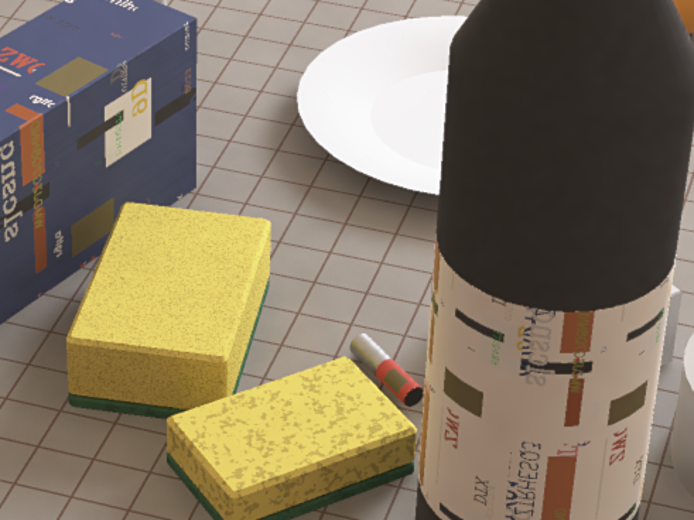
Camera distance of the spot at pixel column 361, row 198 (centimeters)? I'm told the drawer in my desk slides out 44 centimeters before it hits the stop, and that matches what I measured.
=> Somewhere near 118.8 centimeters.
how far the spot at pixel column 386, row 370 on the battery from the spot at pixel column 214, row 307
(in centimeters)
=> About 8.1 centimeters.
